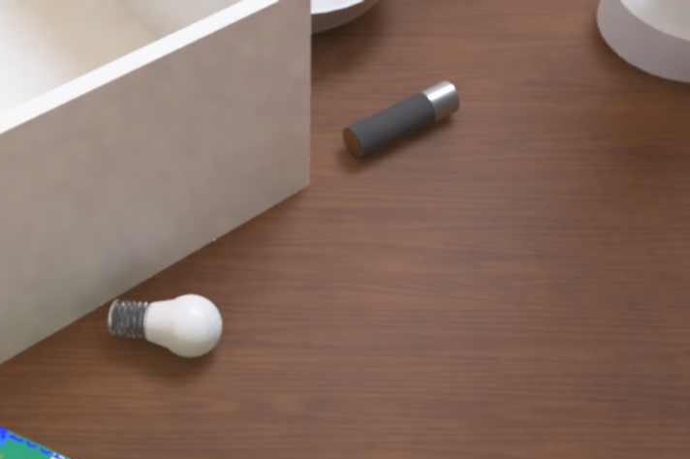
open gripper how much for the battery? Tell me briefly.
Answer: Around 17 mm, I'd say.
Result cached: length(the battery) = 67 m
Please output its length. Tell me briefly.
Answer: 67 m can't be right. It looks like about 67 mm.
